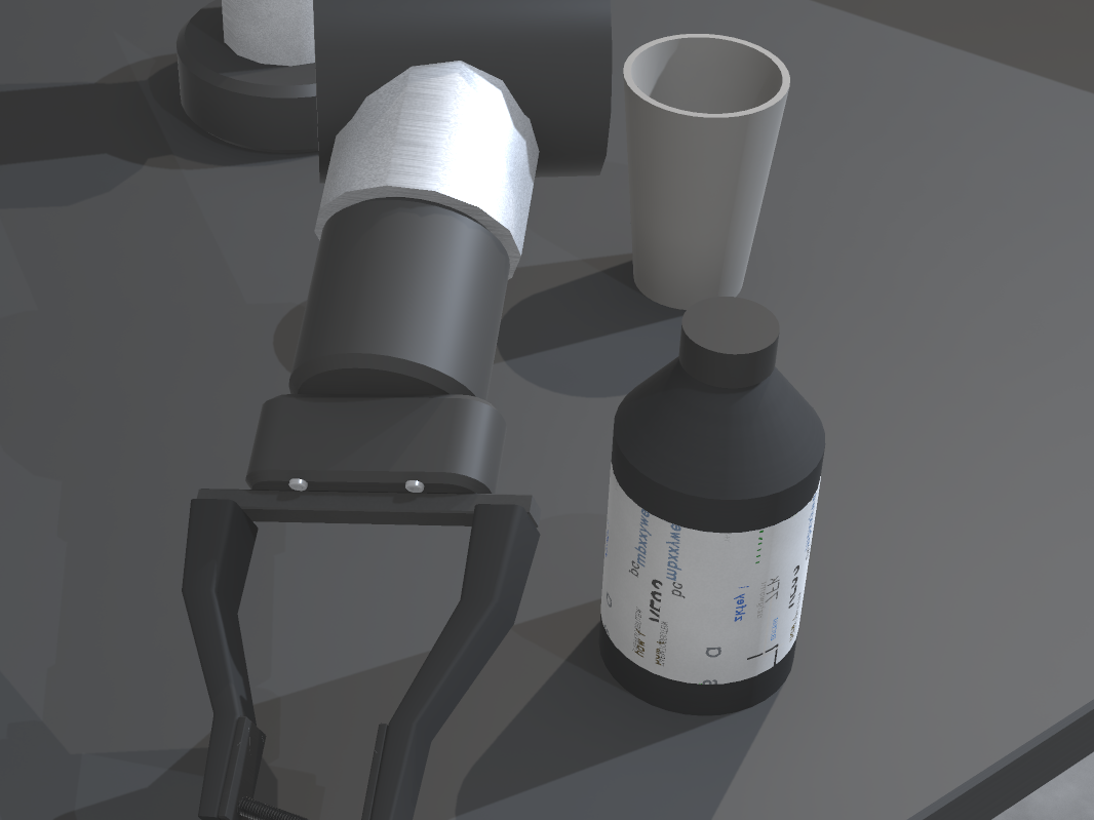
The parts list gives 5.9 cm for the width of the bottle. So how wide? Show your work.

Physical span = 5.9 cm (your figure)
No estimate is needed, so the answer is 5.9 cm.
